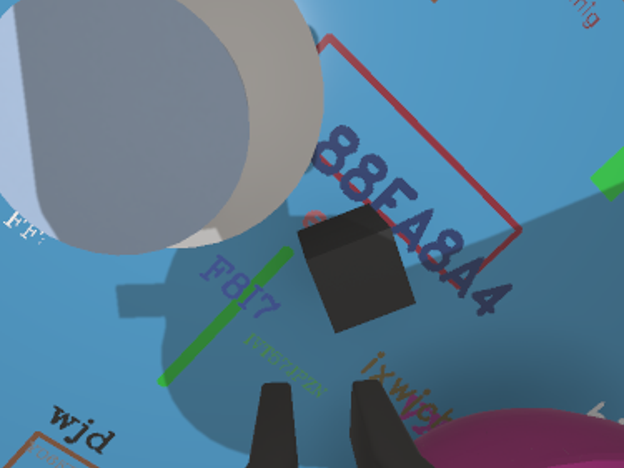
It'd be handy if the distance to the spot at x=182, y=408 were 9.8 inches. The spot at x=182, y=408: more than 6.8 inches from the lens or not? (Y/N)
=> Y
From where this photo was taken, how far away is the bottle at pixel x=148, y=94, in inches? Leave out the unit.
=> 2
